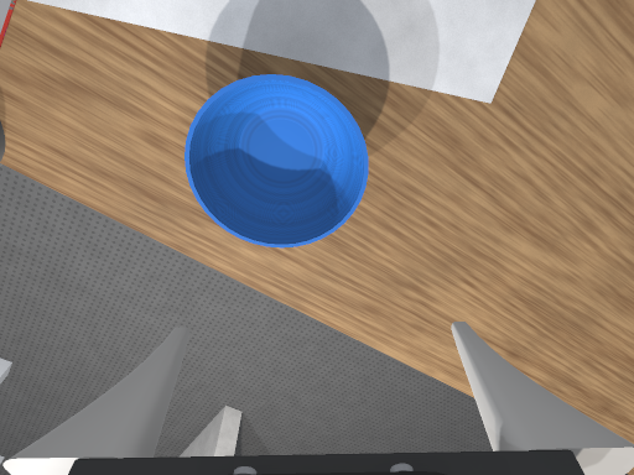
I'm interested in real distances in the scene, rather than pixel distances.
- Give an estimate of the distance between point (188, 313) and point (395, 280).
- 1.204 m
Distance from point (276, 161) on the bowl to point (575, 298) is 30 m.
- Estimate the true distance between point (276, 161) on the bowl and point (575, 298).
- That 30 m doesn't fit this picture. I'd estimate 0.316 m.
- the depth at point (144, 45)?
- 0.252 m
